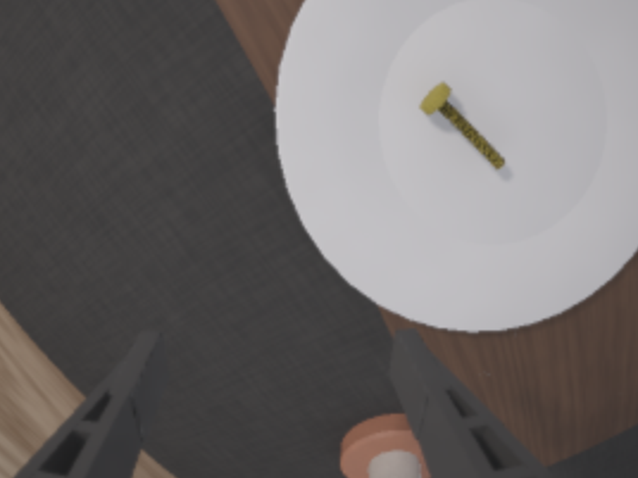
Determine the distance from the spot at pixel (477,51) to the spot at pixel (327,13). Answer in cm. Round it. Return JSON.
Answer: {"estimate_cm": 8}
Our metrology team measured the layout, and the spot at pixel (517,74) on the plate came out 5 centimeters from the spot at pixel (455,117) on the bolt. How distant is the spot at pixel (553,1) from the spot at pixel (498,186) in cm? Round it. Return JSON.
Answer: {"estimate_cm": 12}
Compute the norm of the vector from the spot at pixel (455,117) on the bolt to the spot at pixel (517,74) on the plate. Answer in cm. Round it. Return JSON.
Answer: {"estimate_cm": 5}
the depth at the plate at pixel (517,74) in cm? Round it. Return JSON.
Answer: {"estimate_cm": 21}
